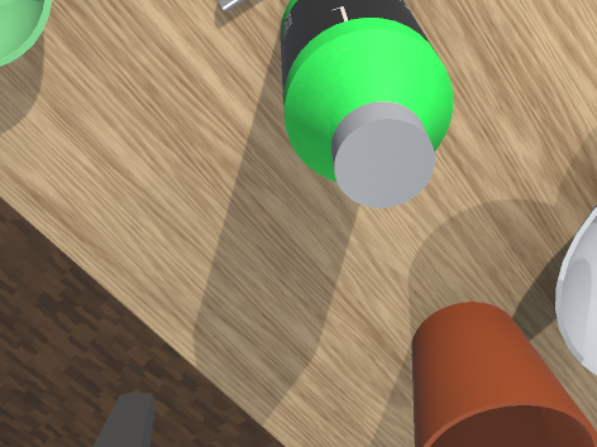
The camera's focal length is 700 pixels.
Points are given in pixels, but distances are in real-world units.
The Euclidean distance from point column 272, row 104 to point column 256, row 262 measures 94mm.
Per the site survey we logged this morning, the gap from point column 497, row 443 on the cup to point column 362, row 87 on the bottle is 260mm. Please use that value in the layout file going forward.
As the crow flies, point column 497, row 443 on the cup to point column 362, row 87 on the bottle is 260mm.
